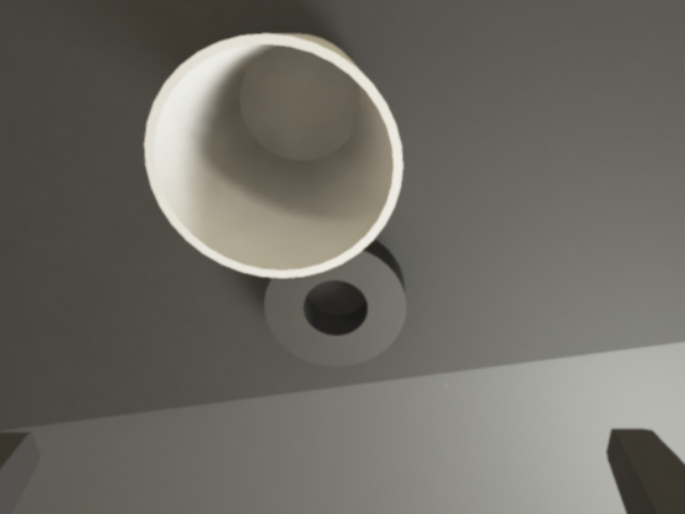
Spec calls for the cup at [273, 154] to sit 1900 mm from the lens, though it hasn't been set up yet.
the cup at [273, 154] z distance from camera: 307 mm
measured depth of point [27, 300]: 354 mm
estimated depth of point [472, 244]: 329 mm
